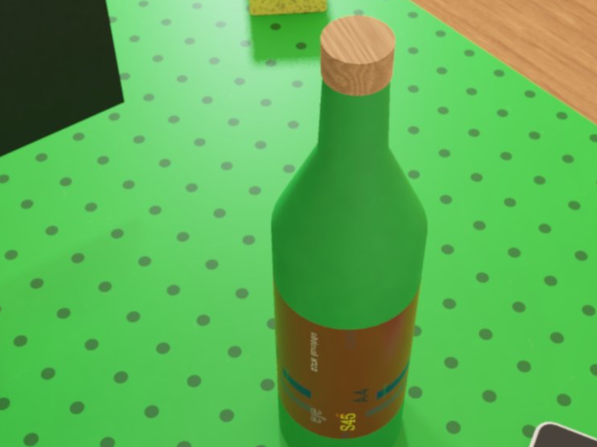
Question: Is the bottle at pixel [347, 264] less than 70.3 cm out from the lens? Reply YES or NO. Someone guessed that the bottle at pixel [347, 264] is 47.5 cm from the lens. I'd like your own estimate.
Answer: YES

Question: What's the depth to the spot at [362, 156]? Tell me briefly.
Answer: Somewhere near 45.1 cm.

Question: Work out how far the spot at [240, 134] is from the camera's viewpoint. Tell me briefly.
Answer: 80.8 cm.

